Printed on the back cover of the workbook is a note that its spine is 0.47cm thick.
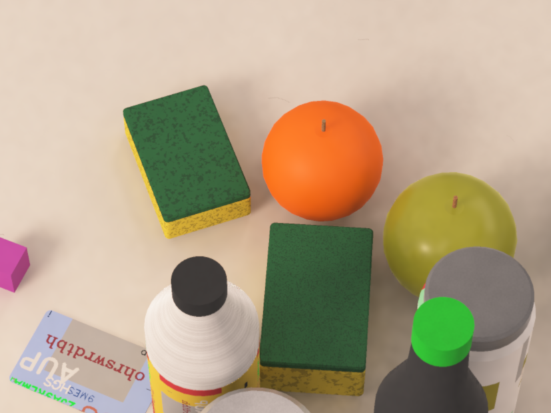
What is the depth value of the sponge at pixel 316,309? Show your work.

Actual span: about 6.2 cm
Edges: (263, 306), (368, 312)
Apparent span = sqrt((368 - 263)^2 + (312 - 306)^2) = 105 px
Focal length: about 2140 px
Depth = focal length * actual span / apparent span = 2140 * 6.2 / 105 = 126.4 cm
